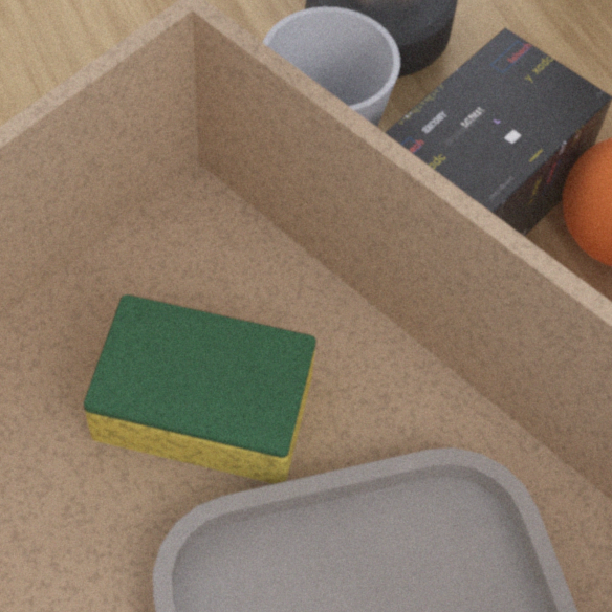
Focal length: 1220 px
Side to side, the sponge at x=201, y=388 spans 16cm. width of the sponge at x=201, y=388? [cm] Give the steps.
True span: about 16.0 cm (from the question)
Answer: 16.0 cm
